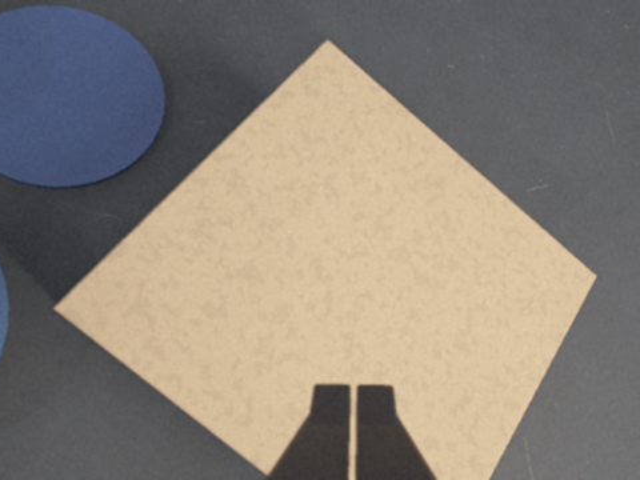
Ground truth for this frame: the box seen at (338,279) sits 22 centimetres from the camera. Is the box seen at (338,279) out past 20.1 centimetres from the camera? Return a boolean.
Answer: True
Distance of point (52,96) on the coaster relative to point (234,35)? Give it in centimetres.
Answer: 9.9
